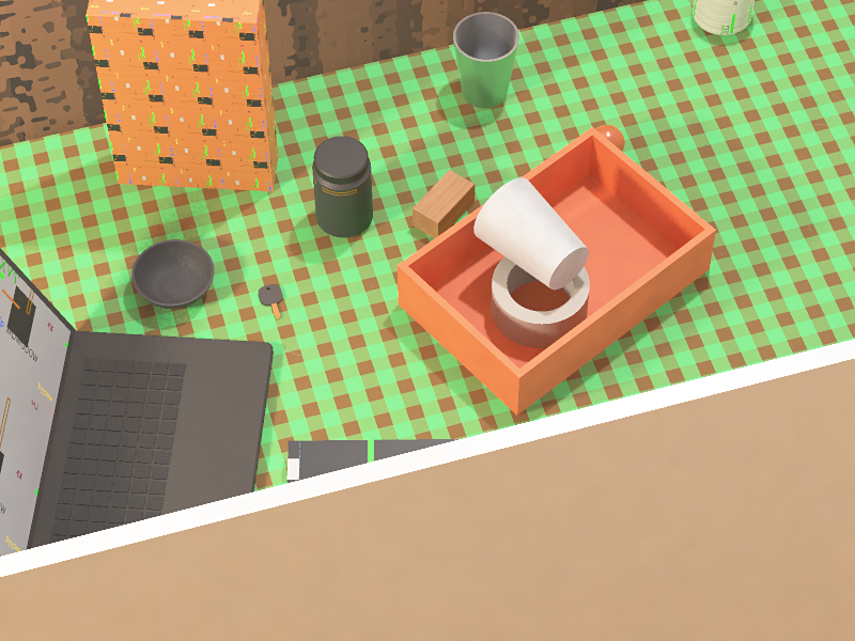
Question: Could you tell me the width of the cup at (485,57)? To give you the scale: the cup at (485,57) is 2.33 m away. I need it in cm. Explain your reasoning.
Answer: Distance: about 233.0 cm (your figure)
Edge pixels: (456, 60), (514, 60)
Span in the image = 514 - 456 = 58 px
Focal length: about 2260 px
Physical span = distance * span in the image / focal length = 233.0 * 58 / 2260 = 6.0 cm
